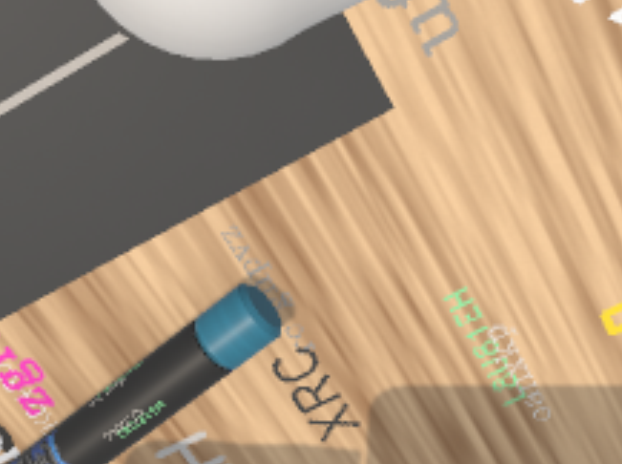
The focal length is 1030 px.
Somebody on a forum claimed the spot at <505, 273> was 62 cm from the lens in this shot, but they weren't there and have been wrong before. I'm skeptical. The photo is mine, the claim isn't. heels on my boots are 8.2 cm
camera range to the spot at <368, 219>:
16 cm
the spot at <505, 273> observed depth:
16.5 cm
